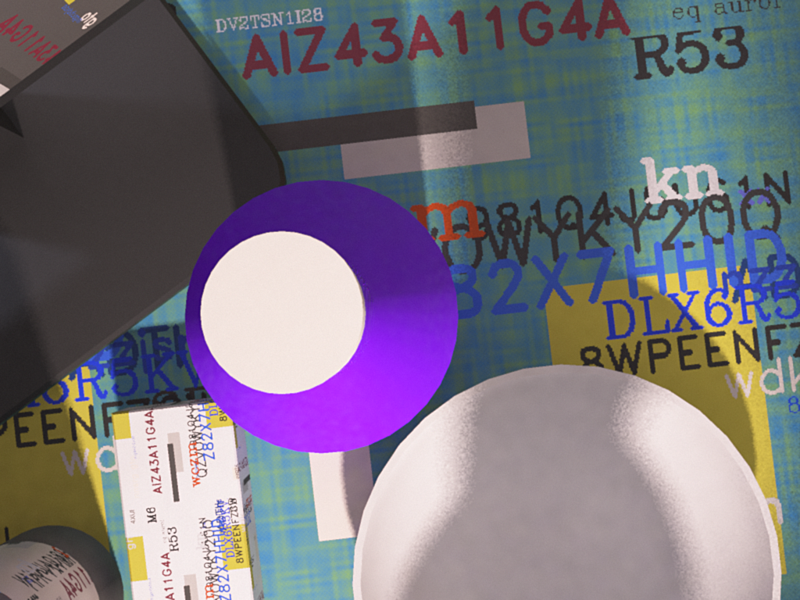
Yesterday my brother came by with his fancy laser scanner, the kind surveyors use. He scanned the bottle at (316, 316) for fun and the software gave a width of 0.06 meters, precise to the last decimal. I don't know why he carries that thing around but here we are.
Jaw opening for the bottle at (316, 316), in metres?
0.06 meters
